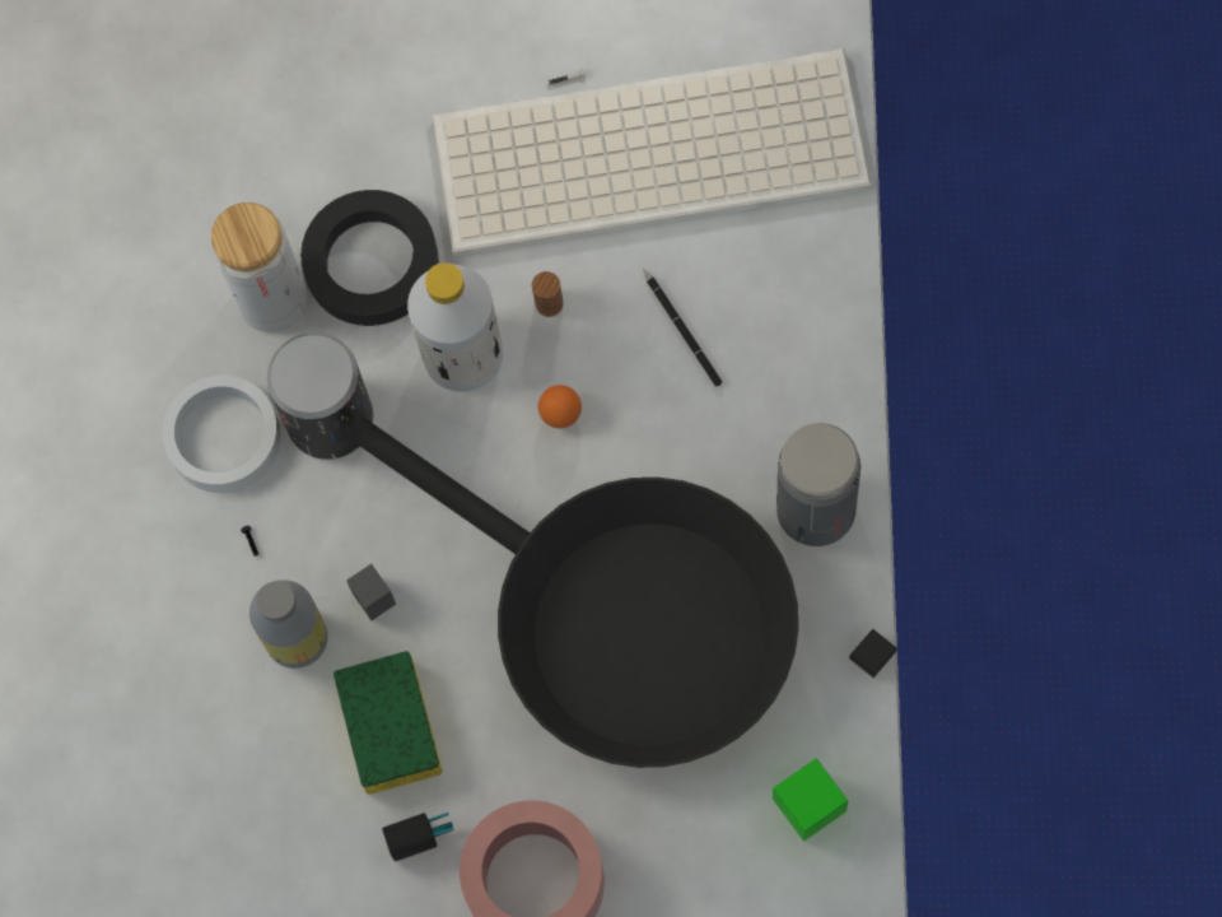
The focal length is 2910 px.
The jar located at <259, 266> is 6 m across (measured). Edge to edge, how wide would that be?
Roughly 6 cm. The 6 m figure must have the wrong number or unit.

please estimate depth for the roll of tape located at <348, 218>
Roughly 247 cm from the viewpoint.

